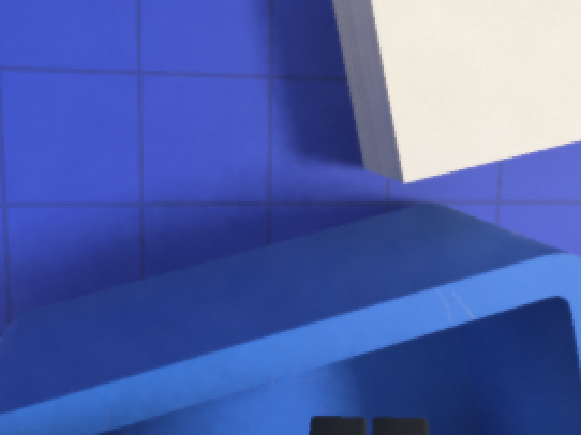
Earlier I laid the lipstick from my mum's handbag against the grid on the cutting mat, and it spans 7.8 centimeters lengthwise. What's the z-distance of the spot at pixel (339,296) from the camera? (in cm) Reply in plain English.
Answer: Estimated at 14.6 centimeters.
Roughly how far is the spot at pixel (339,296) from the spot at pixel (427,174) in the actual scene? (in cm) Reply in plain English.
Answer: About 3.9 centimeters.
